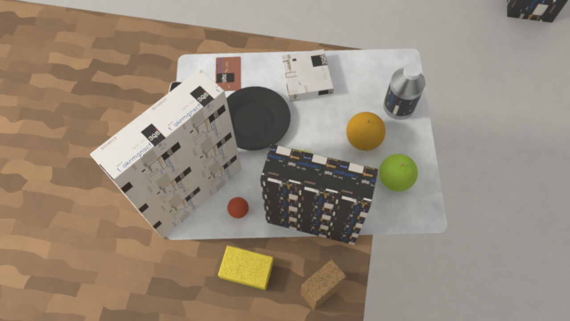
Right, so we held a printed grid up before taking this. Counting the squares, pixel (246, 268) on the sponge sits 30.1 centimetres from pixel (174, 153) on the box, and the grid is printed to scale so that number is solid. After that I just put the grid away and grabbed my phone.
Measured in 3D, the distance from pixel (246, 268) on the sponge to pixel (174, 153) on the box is 30.1 centimetres.
